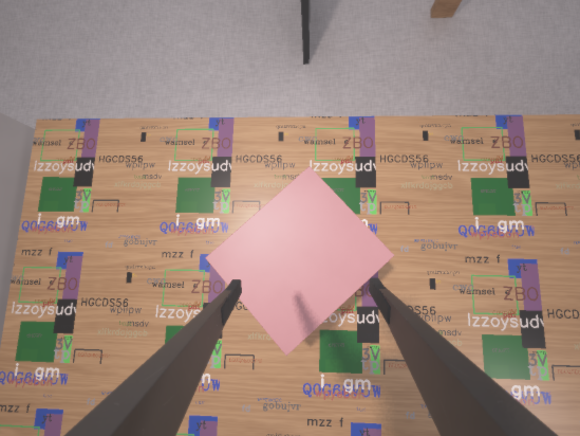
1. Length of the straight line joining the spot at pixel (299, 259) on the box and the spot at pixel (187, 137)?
about 28.5 centimetres
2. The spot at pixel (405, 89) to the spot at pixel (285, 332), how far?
about 148.3 centimetres
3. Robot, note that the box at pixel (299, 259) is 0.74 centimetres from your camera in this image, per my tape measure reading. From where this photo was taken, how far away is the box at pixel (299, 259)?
It looks closer to 25.5 centimetres, so I'd double-check that 0.74 centimetres.
